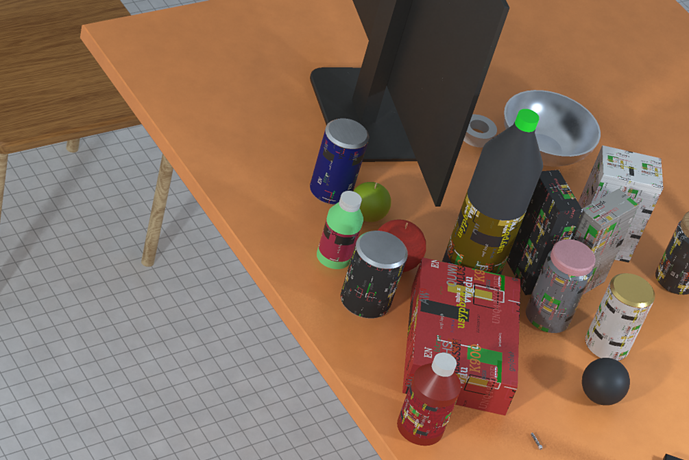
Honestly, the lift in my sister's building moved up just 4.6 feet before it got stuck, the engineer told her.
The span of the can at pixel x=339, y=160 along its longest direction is 0.4 feet.
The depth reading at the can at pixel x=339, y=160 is 8.7 feet.
